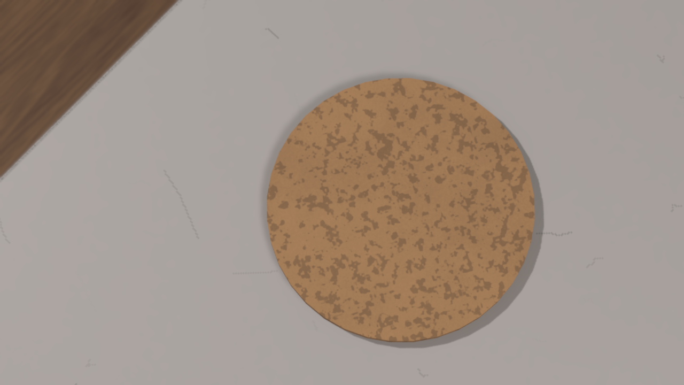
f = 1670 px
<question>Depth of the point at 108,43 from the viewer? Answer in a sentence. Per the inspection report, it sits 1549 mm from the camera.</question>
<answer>Along the camera's viewing axis, the point at 108,43 is 1549 mm out.</answer>
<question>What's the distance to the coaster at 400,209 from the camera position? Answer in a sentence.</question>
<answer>Relative to the camera, the coaster at 400,209 sits at a depth of 586 mm.</answer>
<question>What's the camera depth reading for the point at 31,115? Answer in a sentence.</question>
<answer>The distance from the camera to the point at 31,115 is 1534 mm.</answer>
